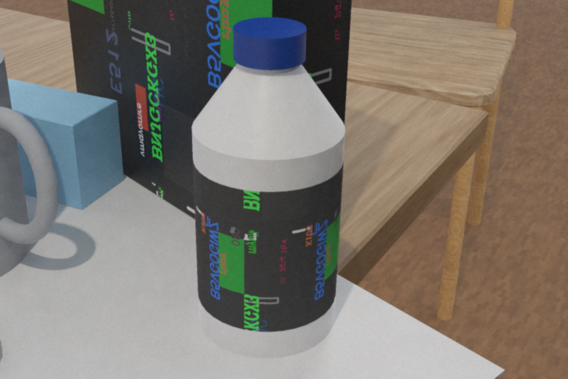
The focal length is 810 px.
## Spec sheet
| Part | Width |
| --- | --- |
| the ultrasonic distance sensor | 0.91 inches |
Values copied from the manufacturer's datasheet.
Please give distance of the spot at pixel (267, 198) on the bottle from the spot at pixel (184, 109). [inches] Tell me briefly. Looks like 5 inches.
